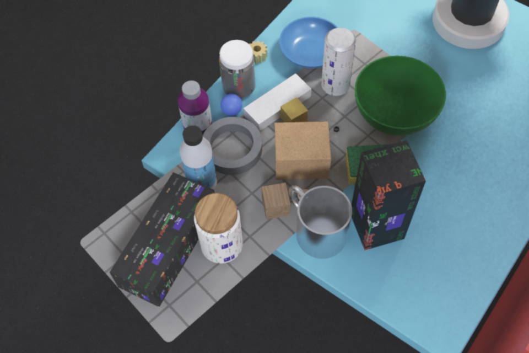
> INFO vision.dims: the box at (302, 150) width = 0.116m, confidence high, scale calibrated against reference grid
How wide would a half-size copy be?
0.058m
